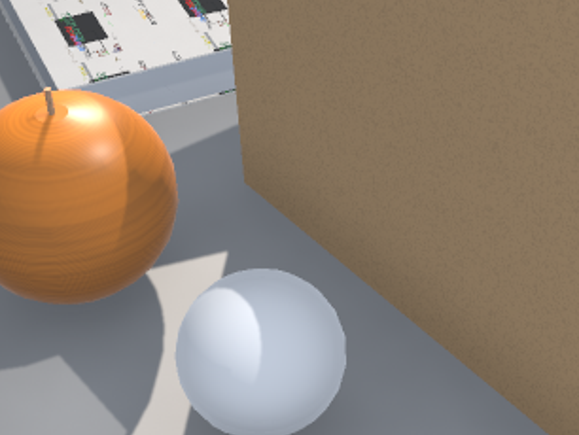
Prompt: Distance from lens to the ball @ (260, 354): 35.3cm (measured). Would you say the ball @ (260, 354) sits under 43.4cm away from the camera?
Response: Yep

